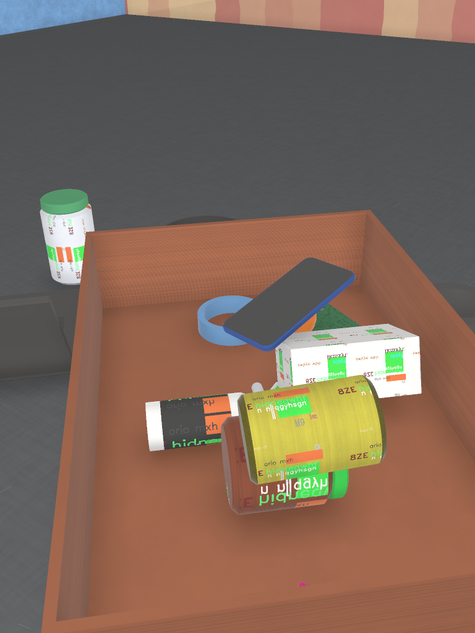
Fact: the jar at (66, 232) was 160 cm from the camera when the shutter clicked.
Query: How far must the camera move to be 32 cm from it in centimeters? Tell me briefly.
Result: It works out to 128 cm.
